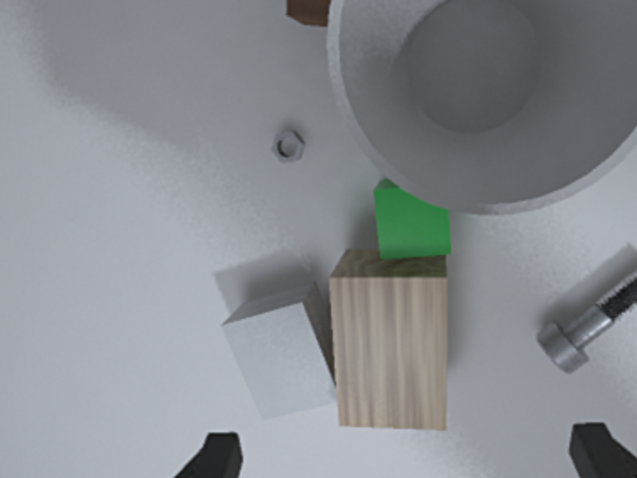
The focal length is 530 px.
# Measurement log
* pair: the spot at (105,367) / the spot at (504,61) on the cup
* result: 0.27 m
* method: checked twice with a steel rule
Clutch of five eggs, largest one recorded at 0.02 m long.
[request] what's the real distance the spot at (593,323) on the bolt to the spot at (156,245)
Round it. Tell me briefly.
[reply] Straight line: 0.22 m.
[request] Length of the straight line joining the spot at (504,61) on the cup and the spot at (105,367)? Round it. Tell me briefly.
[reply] 0.27 m
